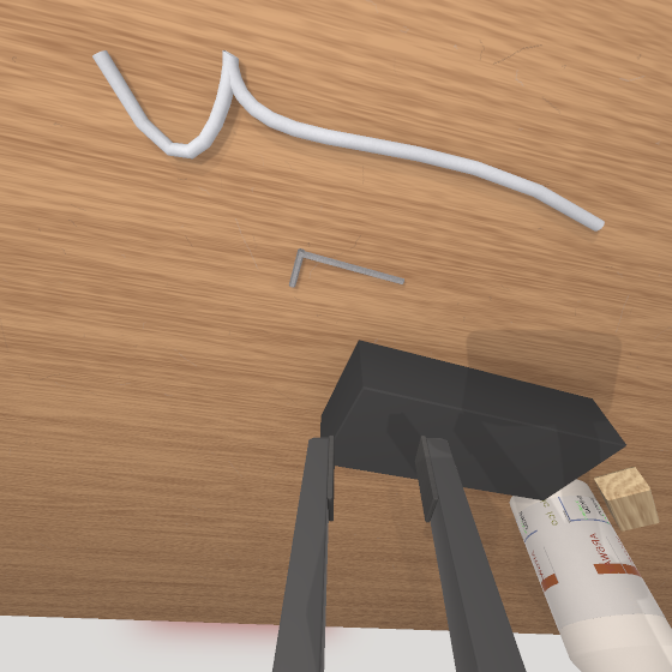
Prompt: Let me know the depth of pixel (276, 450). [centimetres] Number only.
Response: 26.7

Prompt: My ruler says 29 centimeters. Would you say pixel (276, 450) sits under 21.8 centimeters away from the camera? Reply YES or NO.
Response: NO

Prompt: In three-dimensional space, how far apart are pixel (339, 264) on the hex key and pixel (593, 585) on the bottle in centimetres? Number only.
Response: 30.8

